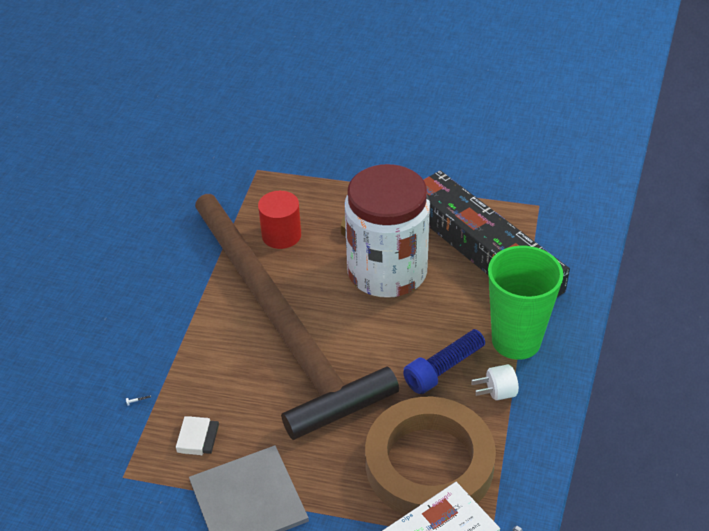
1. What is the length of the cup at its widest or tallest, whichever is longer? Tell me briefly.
Roughly 110 mm.
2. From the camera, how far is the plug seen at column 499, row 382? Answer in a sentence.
I'd estimate 968 mm.
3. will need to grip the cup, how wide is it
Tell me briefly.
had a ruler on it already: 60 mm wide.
60 mm
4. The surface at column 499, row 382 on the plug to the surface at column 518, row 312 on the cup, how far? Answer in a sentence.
I get 67 mm.
